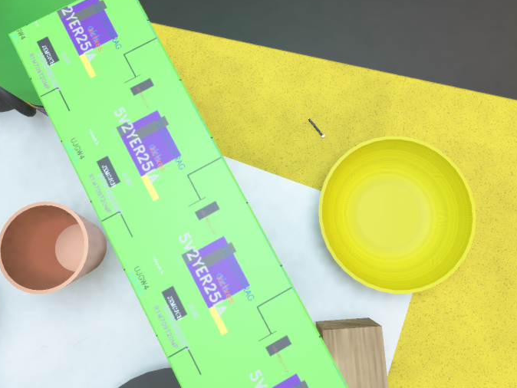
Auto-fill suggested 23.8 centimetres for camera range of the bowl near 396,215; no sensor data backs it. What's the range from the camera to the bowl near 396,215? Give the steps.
Real span ≈ 14.0 cm
Edges: (340, 158), (453, 271)
Span in the image = sqrt((453 - 340)^2 + (271 - 158)^2) = 160 px
Focal length ≈ 510 px
Depth = focal length * real span / span in the image = 510 * 14.0 / 160 = 44.6 cm
